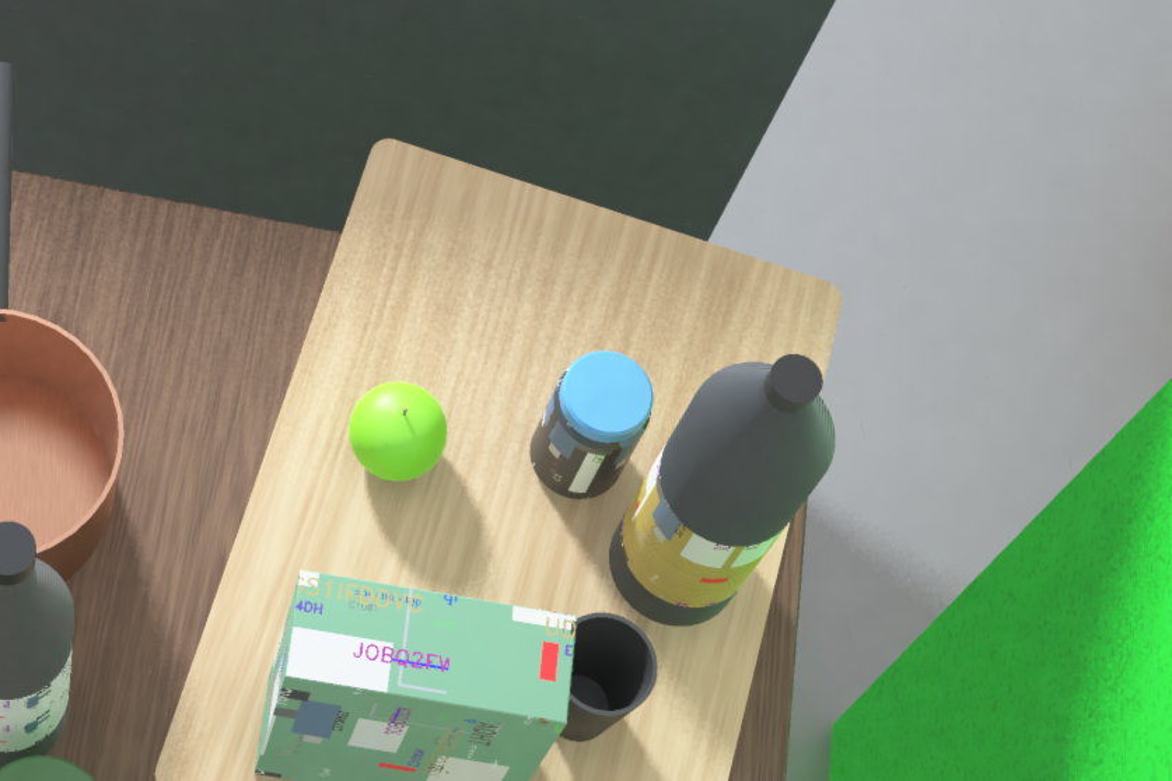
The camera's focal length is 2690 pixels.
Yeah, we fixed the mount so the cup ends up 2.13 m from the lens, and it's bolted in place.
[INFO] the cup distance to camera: 2.13 m
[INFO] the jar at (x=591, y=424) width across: 0.08 m
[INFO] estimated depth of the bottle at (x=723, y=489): 1.94 m
